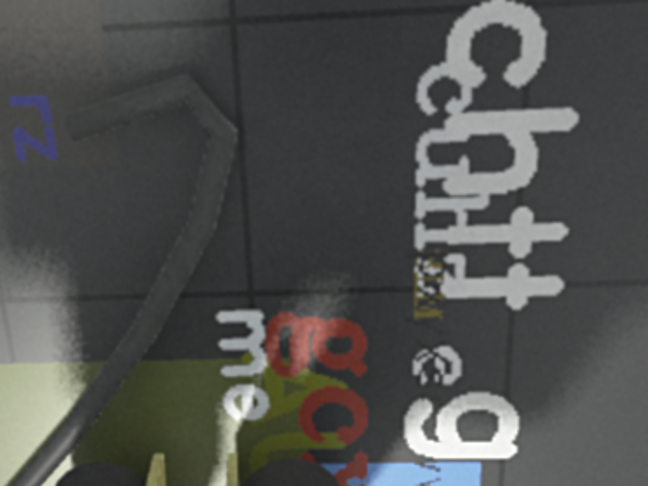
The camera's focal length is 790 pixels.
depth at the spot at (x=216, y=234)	94mm.
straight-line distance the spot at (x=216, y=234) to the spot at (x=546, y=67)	41mm.
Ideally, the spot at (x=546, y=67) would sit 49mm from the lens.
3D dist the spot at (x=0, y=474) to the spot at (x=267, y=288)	46mm.
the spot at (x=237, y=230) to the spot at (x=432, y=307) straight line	25mm.
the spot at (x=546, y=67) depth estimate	88mm.
